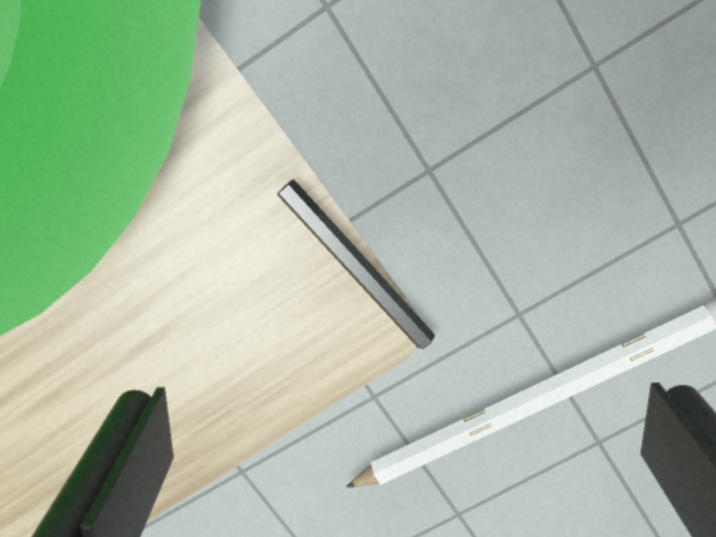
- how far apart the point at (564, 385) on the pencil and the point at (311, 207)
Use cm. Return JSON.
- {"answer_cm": 9.4}
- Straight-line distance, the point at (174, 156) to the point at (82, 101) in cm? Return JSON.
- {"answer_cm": 2.9}
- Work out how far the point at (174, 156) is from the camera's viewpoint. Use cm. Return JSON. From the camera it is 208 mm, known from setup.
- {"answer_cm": 20.8}
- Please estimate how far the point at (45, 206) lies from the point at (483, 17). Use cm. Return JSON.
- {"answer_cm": 13.2}
